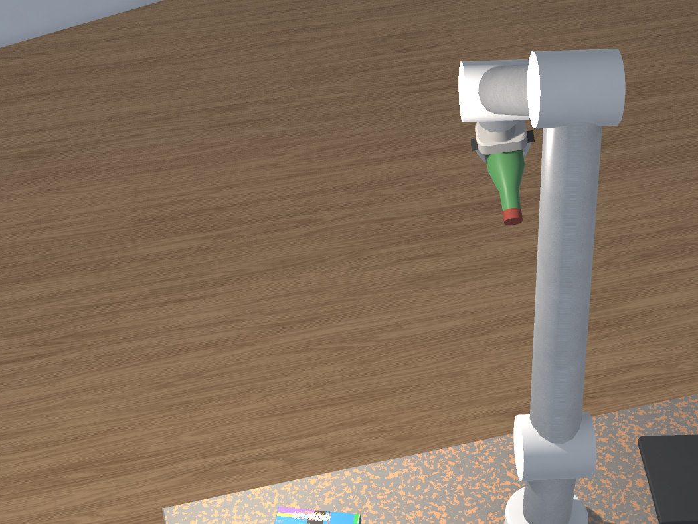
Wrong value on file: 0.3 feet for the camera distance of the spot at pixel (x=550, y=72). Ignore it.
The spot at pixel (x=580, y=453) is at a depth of 5.2 feet.
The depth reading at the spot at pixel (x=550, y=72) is 4.4 feet.
